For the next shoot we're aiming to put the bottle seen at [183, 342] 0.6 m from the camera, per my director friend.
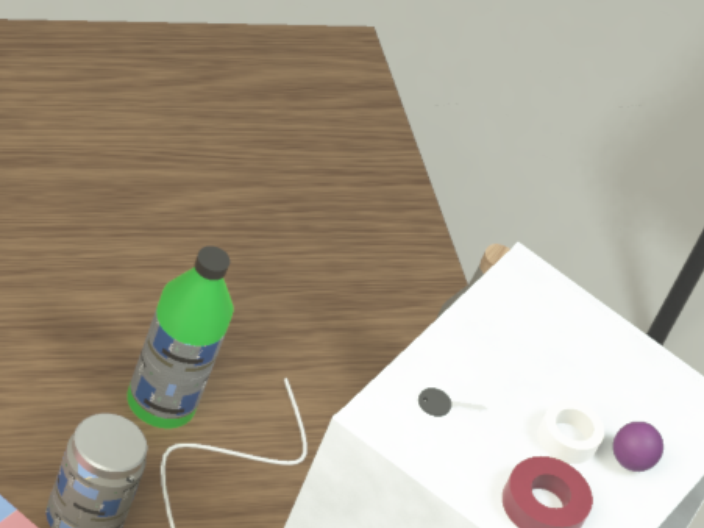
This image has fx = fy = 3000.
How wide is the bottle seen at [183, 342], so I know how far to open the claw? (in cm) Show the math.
Distance from the camera ≈ 275.2 cm
Edge pixels: (152, 324), (219, 349)
Span in pixels = √((219 - 152)² + (349 - 324)²) = 72 px
True span = distance from the camera × span in pixels / focal length = 275.2 × 72 / 3000 = 6.6 cm
